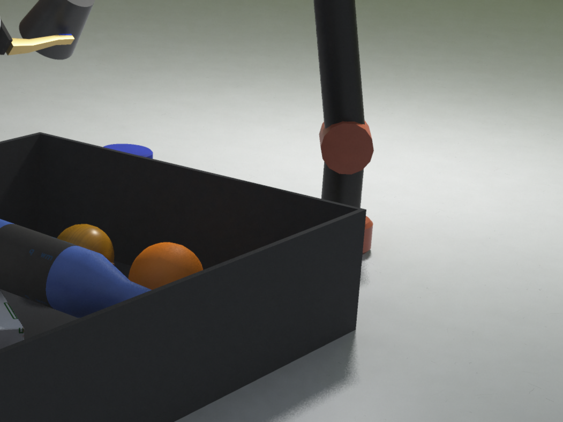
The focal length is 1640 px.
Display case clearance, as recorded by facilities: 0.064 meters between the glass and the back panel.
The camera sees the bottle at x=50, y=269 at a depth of 1.4 meters.
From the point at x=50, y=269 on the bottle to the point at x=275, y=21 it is 1.9 meters.
